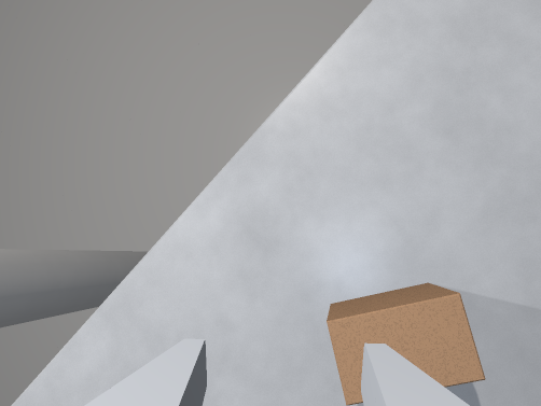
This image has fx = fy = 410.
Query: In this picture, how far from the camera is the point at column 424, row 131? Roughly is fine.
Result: 0.3 m
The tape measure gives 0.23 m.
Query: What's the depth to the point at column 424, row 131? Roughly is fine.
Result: 0.23 m
